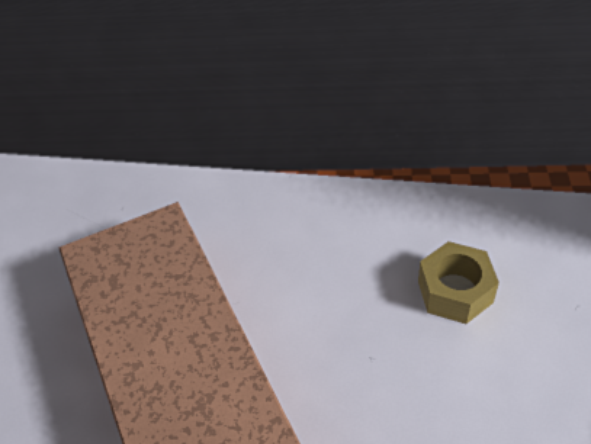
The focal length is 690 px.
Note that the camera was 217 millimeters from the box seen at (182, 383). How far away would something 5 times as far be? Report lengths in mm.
1085 millimeters

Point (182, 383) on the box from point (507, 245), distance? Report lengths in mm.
about 141 millimeters

